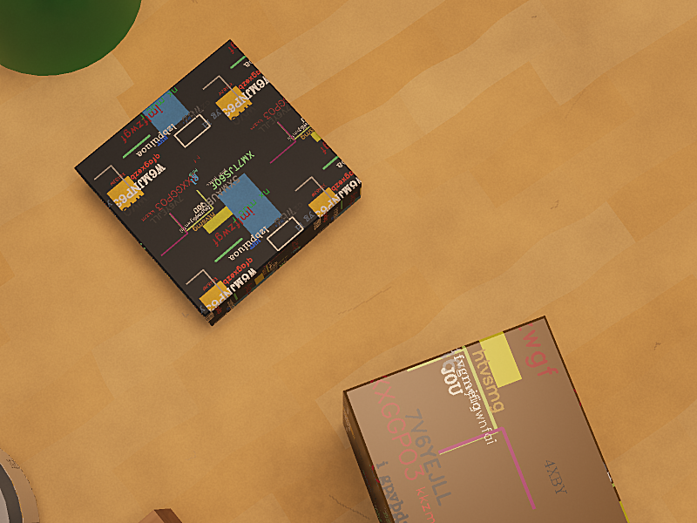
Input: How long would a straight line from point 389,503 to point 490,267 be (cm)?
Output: approximately 19.6 centimetres
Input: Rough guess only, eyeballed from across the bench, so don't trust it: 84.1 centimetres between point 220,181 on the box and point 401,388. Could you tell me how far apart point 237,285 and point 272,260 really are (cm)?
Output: approximately 1.8 centimetres
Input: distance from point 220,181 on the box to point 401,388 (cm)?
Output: approximately 17.8 centimetres
